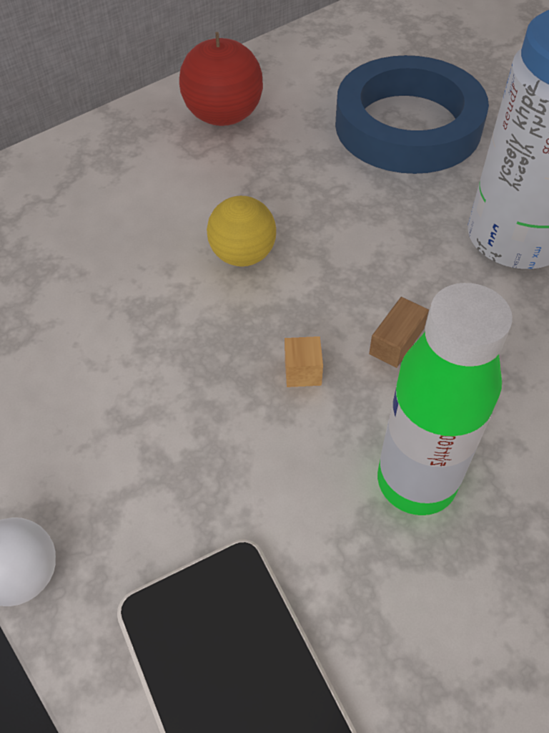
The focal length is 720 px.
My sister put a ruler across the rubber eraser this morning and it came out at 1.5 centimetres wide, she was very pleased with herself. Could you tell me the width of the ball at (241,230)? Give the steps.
Depth ~ 44.4 cm
Opposite edges: (211, 246), (272, 215)
Size in pixels = sqrt((272 - 211)**2 + (246 - 215)**2) = 68 px
Real size = depth * size in pixels / focal length = 44.4 * 68 / 720 = 4.2 cm
